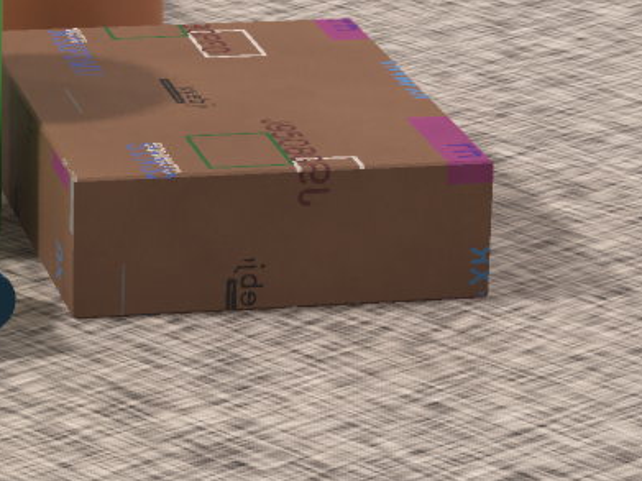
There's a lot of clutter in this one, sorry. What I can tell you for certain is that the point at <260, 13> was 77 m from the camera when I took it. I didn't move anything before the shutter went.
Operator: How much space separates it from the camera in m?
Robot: I think there's been a mix-up: it looks like 1.337 m, not 77 m.
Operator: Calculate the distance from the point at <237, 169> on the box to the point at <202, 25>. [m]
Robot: 0.15 m
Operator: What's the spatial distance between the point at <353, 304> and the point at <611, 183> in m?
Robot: 0.143 m
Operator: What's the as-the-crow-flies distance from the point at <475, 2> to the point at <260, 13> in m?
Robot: 0.079 m
